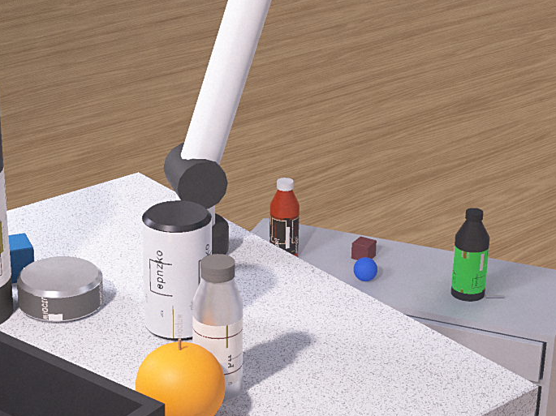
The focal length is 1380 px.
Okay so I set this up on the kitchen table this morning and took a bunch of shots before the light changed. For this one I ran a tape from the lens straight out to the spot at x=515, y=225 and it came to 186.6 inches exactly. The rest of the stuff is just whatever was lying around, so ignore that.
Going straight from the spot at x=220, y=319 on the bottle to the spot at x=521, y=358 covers 61 inches.
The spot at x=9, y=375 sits 59.1 inches from the camera.
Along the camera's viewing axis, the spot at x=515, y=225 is 186.6 inches out.
